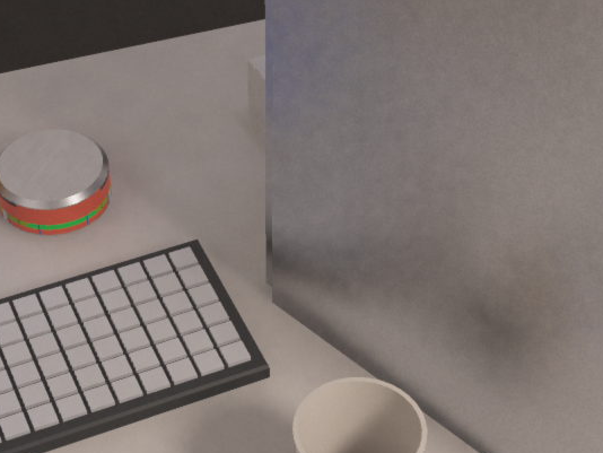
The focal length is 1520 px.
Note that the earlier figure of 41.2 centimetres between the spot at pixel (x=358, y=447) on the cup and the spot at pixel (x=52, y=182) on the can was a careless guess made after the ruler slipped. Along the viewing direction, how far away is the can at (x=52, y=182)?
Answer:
109.3 centimetres
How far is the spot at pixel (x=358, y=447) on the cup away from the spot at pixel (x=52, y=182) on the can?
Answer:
31.3 centimetres
